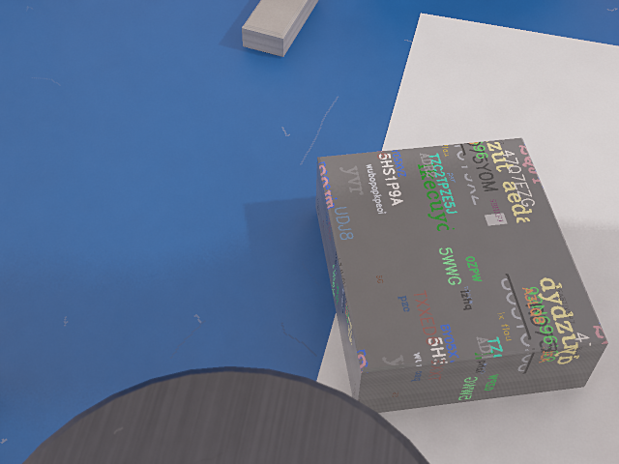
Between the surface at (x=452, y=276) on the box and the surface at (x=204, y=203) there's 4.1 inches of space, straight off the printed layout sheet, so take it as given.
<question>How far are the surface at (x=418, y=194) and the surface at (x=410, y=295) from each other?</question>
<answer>1.6 inches</answer>
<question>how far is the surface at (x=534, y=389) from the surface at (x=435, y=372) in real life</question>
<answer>1.5 inches</answer>
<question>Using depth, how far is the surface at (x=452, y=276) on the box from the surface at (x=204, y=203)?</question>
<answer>4.1 inches</answer>
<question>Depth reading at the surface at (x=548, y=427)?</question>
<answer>10.5 inches</answer>
